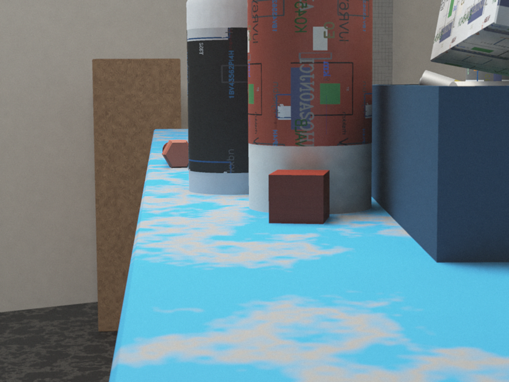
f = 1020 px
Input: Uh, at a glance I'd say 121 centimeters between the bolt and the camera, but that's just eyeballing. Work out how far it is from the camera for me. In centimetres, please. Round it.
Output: 93
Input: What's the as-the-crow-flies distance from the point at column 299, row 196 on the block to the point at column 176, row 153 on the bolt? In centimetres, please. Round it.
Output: 39
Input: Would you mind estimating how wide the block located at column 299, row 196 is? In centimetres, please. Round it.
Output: 4
